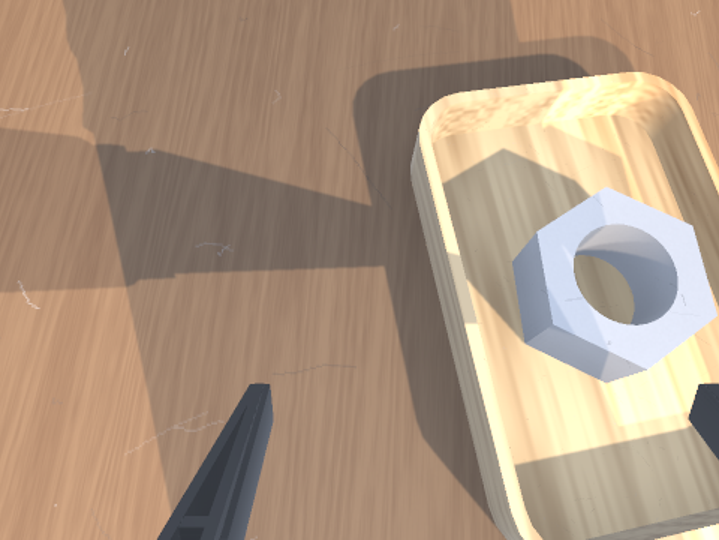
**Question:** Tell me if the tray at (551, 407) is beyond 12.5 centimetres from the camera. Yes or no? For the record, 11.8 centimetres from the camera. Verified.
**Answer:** No.

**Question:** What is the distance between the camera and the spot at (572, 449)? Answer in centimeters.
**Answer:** About 11.5 centimetres.

